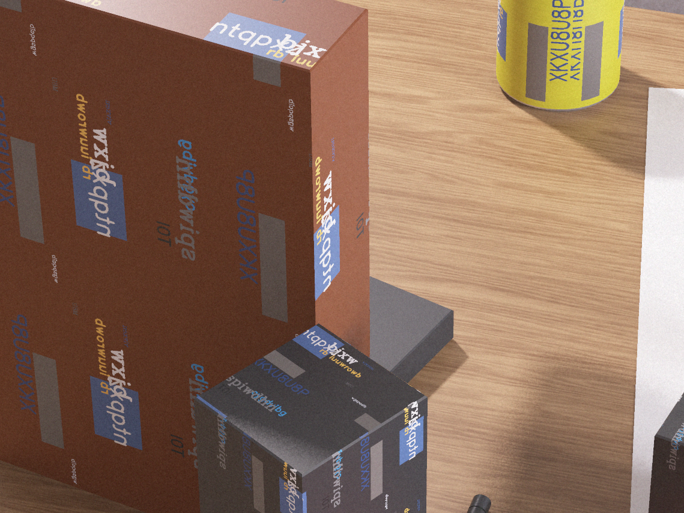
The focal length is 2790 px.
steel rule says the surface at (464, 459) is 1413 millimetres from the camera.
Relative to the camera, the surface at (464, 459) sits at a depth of 1413 millimetres.
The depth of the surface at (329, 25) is 1192 millimetres.
